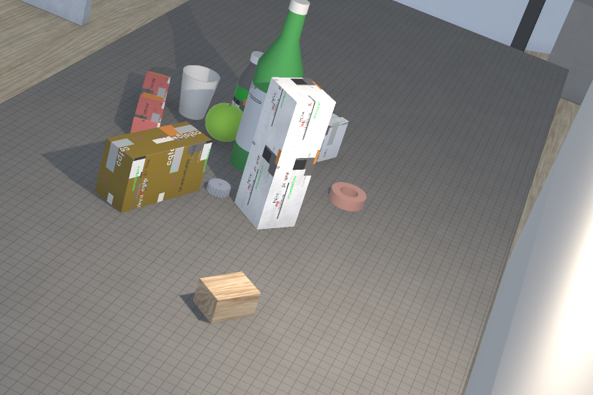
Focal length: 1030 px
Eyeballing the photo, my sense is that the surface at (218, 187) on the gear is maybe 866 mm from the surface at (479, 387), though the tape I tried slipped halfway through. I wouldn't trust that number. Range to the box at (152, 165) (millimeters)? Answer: 1509 mm
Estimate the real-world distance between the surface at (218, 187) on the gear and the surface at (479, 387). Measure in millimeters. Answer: 744 mm
